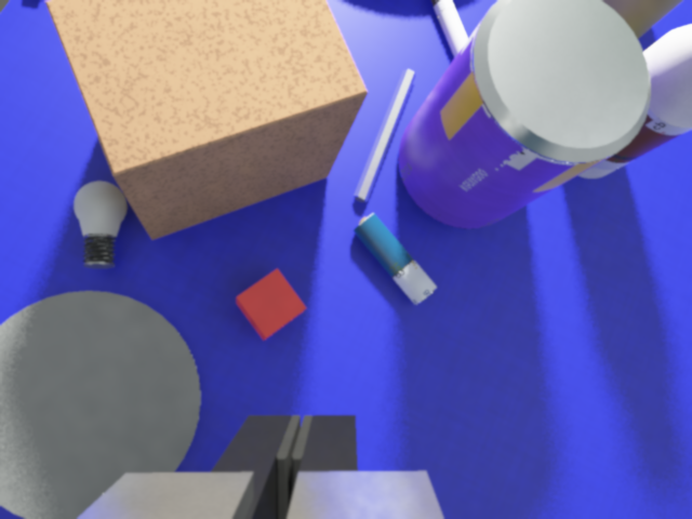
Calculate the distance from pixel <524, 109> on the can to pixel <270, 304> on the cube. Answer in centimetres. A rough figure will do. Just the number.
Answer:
14
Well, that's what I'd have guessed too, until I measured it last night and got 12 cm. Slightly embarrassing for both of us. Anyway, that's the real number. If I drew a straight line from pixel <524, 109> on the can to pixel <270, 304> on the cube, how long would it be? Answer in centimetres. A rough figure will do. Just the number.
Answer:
12
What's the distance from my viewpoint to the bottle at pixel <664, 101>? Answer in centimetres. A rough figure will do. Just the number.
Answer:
23
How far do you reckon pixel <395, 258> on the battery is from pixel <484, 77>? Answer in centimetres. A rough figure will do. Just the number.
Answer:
9
